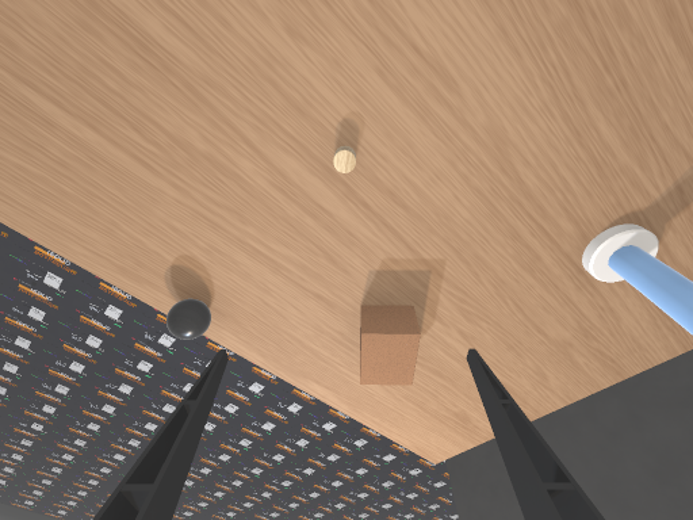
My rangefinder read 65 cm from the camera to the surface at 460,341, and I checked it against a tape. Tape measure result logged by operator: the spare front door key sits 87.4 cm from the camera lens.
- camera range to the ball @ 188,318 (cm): 55
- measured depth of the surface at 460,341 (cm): 65
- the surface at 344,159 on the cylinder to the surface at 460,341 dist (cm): 45.4
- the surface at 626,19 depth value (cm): 36.5
